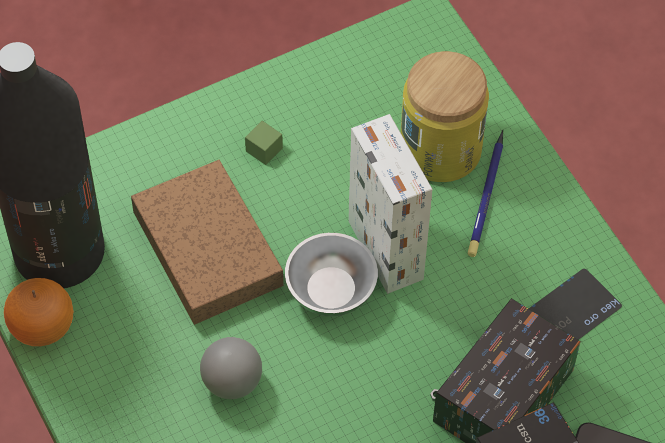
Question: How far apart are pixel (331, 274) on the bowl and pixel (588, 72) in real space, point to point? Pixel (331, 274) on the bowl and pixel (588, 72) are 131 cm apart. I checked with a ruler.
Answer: 131 cm

